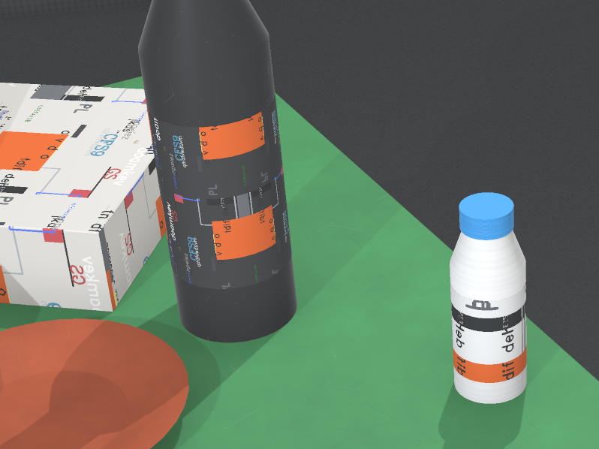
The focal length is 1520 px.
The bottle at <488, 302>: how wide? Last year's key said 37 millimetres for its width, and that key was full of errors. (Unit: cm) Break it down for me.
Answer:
Distance from the camera ≈ 85.3 cm
Endpoints: (451, 299), (525, 296)
Apparent size = √((525 − 451)² + (299 − 296)²) = 74 px
Actual size = distance from the camera × apparent size / focal length = 85.3 × 74 / 1520 = 4.2 cm
